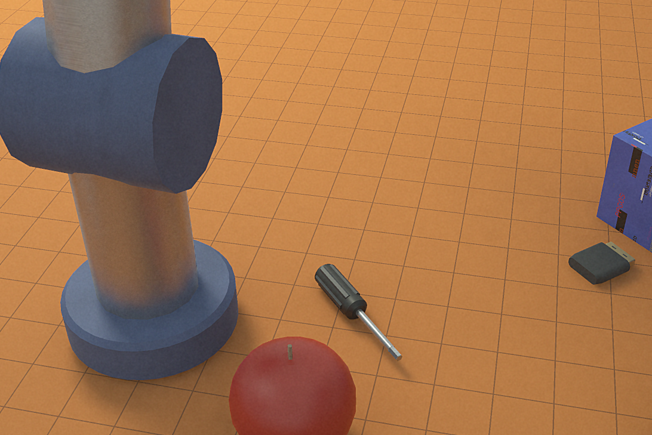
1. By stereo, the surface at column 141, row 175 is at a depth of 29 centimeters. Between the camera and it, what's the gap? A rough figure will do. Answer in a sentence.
It's 29 centimeters, as stated.
